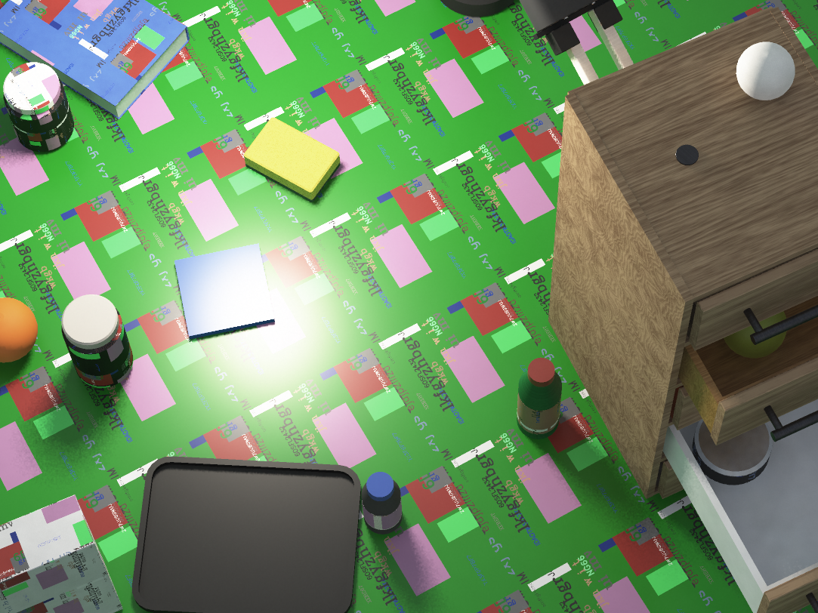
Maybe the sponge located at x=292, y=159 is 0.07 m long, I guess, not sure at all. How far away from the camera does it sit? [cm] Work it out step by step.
Real size ≈ 10.4 cm
Edge pixels: (255, 139), (329, 179)
Apparent size = √((329 − 255)² + (179 − 139)²) = 84 px
Focal length ≈ 2270 px
Distance = focal length × real size / apparent size = 2270 × 10.4 / 84 = 281.0 cm
